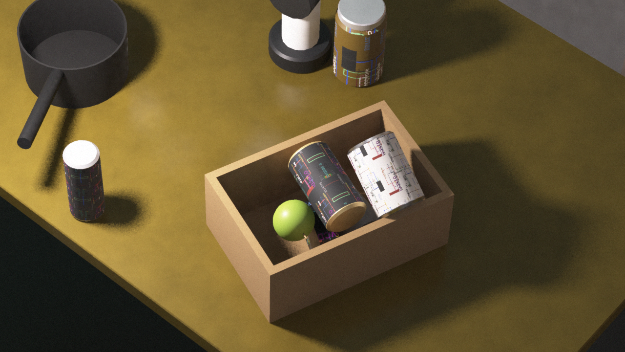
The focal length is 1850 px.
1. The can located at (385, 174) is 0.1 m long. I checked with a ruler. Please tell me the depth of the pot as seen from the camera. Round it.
2.7 m
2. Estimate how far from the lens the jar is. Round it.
2.6 m
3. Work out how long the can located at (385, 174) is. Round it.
0.1 m
